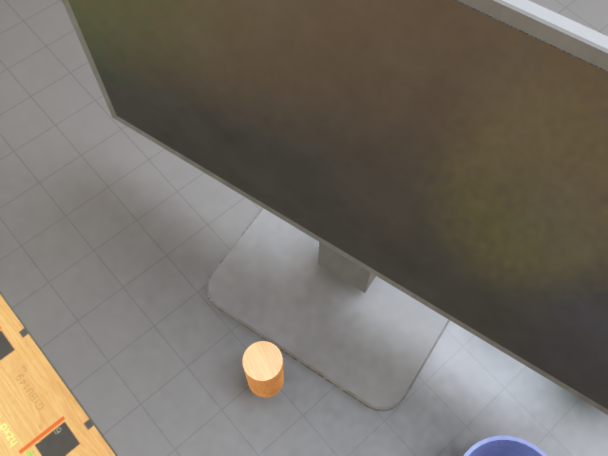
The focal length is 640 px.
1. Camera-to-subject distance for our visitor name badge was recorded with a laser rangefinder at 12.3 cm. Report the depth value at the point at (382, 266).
52.7 cm.
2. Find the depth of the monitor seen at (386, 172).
That's 40.9 cm.
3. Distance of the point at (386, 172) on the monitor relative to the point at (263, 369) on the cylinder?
Estimated: 21.4 cm.
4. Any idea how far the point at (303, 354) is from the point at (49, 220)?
~30 cm
